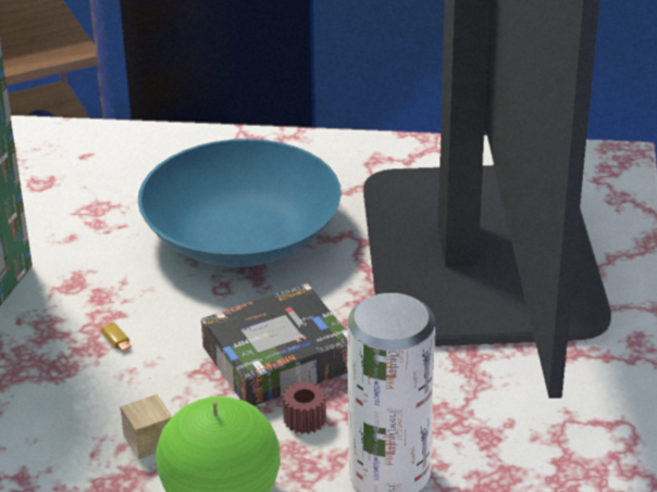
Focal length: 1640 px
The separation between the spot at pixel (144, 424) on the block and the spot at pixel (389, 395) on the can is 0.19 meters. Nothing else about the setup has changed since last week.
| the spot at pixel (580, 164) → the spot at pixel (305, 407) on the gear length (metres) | 0.34 |
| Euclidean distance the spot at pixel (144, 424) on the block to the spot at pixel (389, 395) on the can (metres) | 0.19 |
